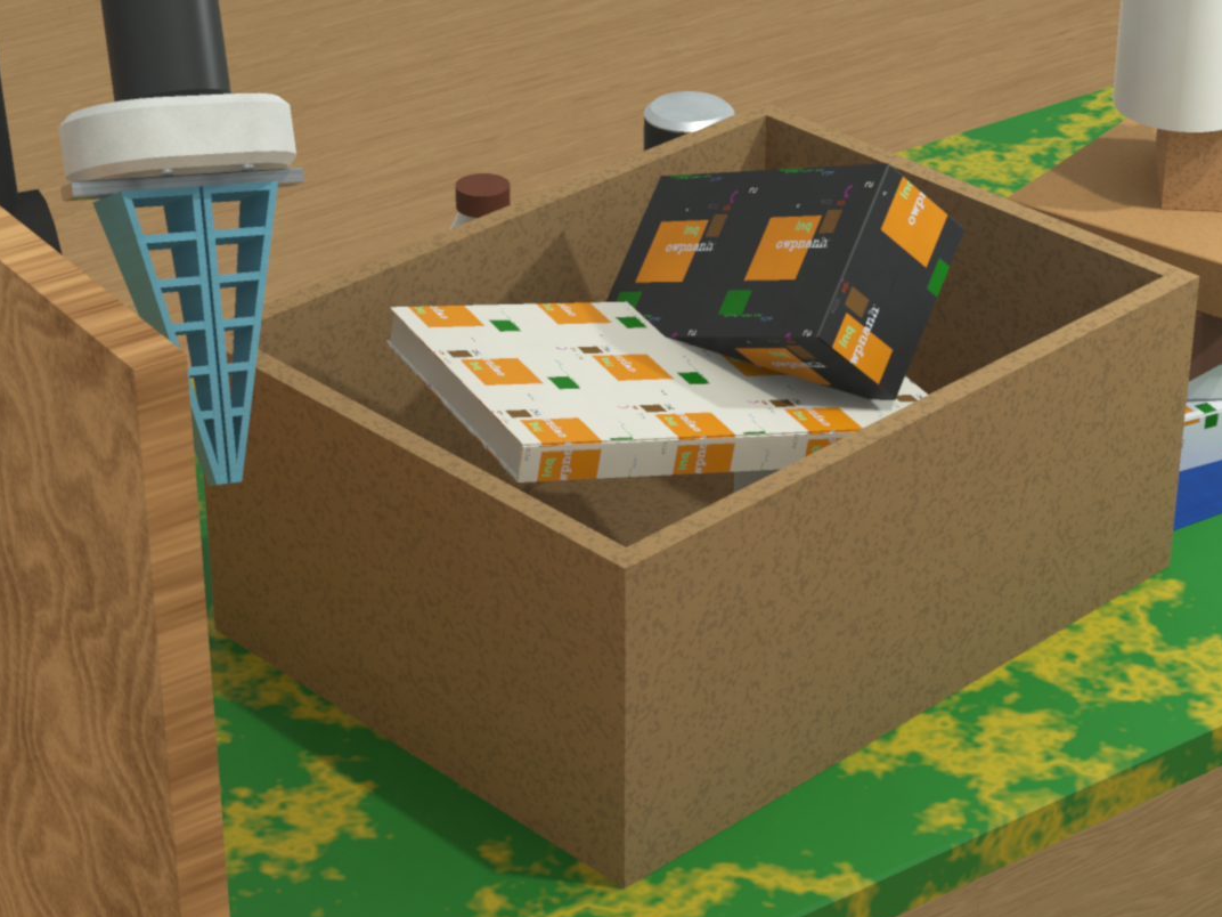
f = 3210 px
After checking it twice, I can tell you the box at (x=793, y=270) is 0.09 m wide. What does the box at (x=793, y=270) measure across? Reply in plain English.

Based on your figure, 0.09 m.

